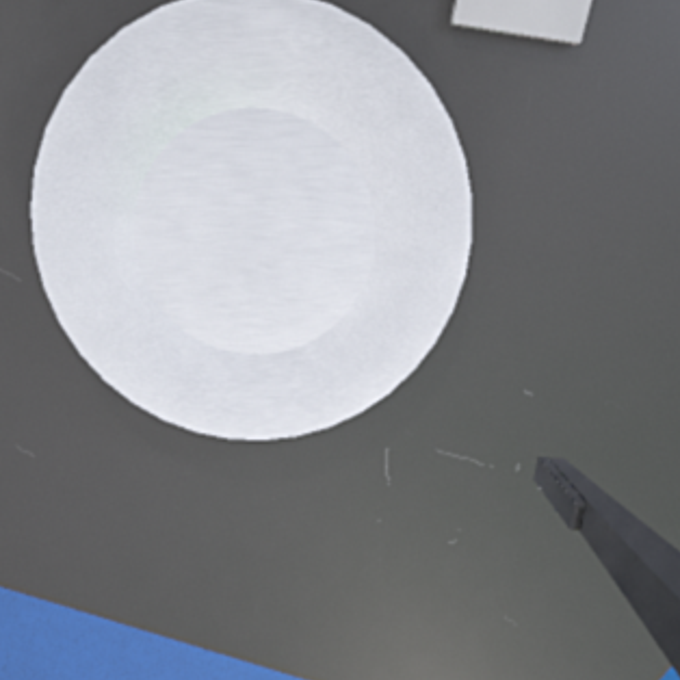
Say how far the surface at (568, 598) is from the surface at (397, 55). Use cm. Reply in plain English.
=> Somewhere around 38.4 centimetres.
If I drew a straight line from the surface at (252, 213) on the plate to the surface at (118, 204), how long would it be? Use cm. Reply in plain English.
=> They're about 7.2 centimetres apart.
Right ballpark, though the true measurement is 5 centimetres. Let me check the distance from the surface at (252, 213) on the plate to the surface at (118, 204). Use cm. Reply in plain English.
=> From what you told me, 5 centimetres.
